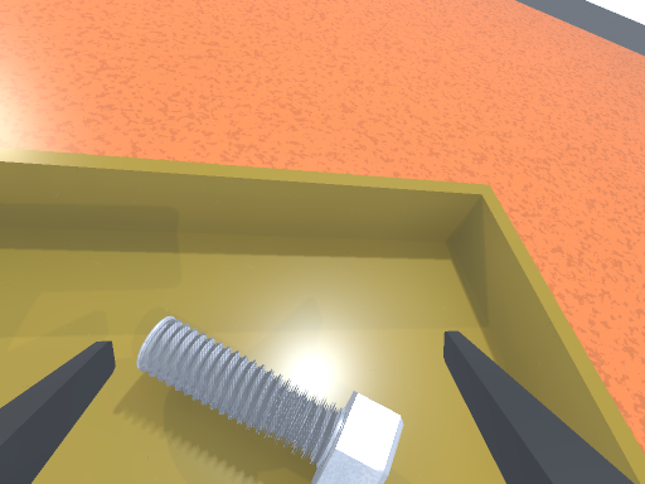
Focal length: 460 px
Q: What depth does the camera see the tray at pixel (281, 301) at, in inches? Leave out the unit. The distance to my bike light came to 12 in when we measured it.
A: 7.6
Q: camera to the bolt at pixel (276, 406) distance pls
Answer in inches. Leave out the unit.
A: 5.4
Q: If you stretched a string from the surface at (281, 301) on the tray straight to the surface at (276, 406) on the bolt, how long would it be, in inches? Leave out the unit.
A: 2.4
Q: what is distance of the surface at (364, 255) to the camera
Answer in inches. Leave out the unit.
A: 8.7
